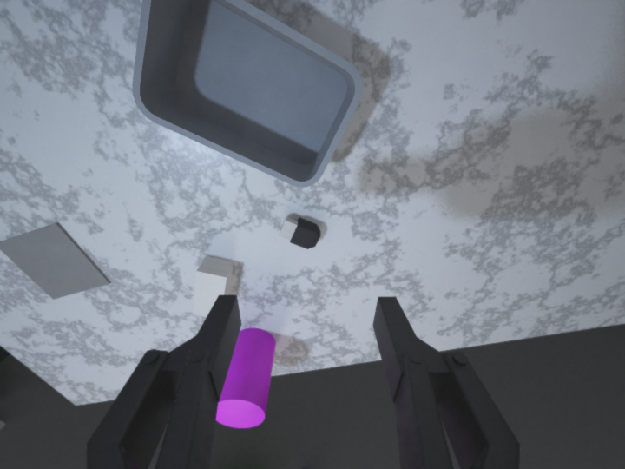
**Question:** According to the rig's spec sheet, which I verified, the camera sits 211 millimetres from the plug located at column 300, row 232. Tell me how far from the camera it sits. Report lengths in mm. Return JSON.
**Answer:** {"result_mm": 211}

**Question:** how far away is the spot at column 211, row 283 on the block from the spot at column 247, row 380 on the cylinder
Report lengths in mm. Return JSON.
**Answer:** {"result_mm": 94}

